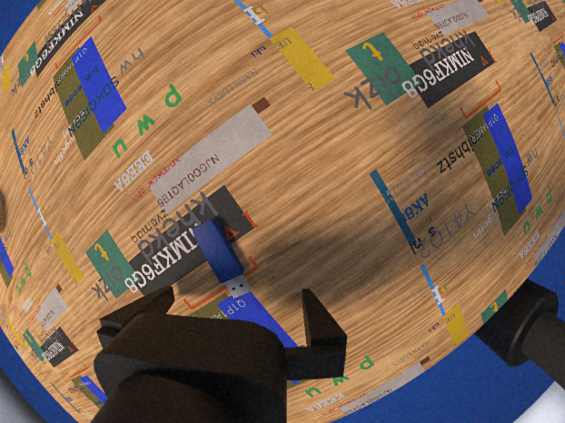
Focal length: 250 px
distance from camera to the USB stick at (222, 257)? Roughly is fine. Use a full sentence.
Measured from the camera, the USB stick at (222, 257) is 14 cm away.
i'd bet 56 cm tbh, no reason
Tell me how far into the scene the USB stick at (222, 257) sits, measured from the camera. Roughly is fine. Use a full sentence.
Seen from the camera, the USB stick at (222, 257) lies at a depth of 14 cm.
